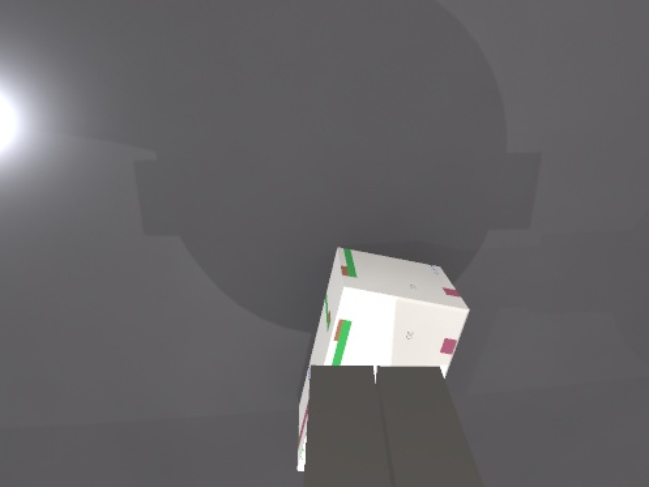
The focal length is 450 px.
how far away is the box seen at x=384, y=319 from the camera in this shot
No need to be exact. ~13 centimetres.
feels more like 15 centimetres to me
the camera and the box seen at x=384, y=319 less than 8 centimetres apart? Nope.
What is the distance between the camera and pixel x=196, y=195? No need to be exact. ~14 centimetres.
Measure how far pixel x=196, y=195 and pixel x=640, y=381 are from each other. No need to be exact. ~18 centimetres.
